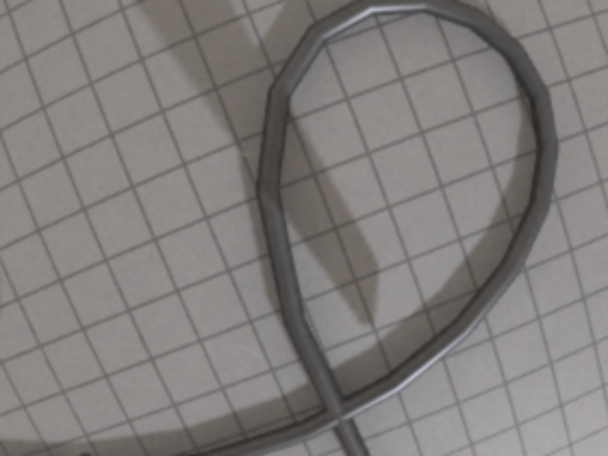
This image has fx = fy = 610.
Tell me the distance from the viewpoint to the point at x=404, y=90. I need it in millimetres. 132 millimetres
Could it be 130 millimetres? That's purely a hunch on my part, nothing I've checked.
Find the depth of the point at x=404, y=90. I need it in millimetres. 132 millimetres
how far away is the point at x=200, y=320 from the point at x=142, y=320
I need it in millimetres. 14 millimetres
